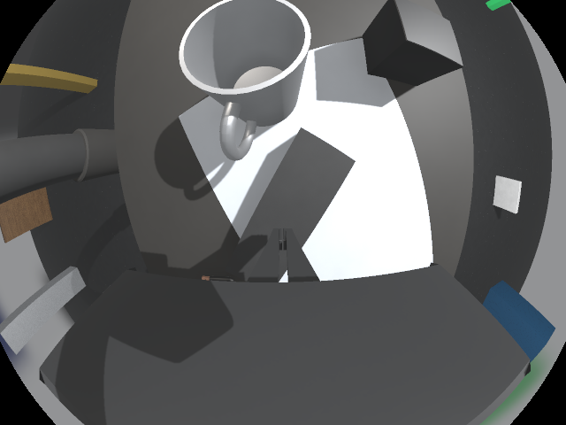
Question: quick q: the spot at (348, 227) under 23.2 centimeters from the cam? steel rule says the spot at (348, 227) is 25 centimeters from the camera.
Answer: No

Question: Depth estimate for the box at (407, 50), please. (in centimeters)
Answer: 11.2 centimeters

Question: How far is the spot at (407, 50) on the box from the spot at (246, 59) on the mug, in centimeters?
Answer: 16.7 centimeters

